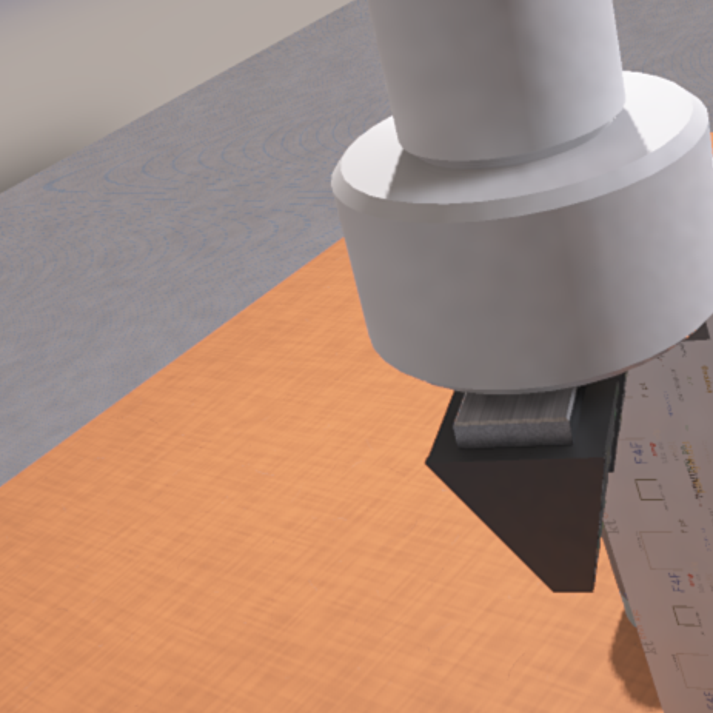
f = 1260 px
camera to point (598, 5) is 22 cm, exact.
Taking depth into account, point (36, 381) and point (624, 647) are 271 cm apart.
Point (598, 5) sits 22 cm from the camera.
